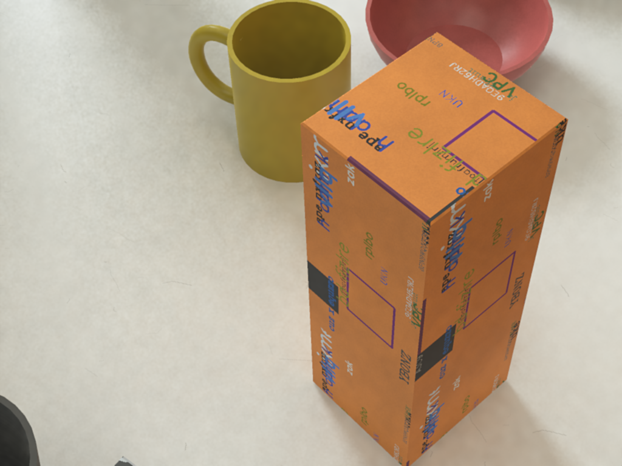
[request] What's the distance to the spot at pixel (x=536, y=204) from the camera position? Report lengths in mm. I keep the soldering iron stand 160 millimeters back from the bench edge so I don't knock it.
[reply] Around 445 millimeters
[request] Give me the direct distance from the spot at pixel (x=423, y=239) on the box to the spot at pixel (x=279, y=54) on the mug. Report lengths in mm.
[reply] Around 305 millimeters
